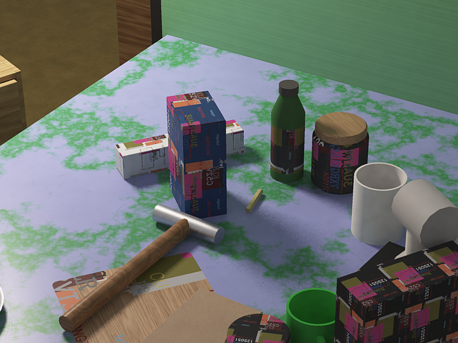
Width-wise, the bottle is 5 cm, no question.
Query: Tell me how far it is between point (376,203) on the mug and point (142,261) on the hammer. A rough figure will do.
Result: About 33 cm.
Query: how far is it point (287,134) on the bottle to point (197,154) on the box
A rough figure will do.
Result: About 16 cm.
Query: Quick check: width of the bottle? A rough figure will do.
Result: 5 cm.
